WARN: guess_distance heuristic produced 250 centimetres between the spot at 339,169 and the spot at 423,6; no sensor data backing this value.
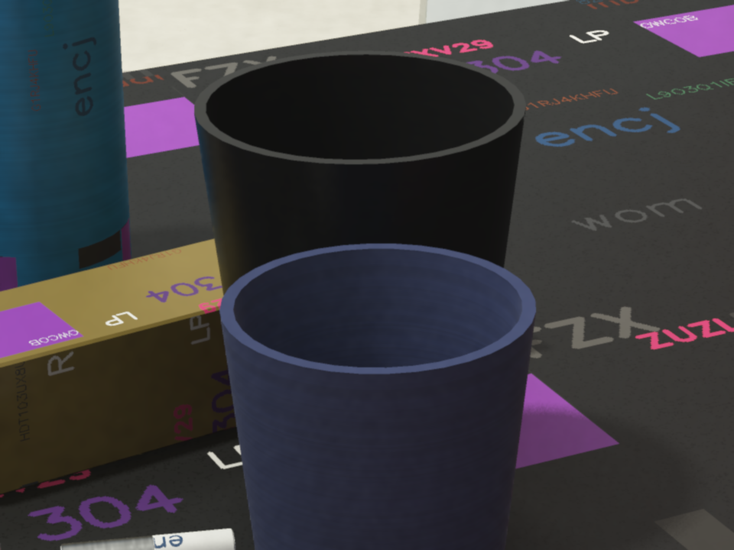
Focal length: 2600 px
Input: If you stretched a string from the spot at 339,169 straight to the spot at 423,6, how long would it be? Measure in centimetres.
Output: 205.4
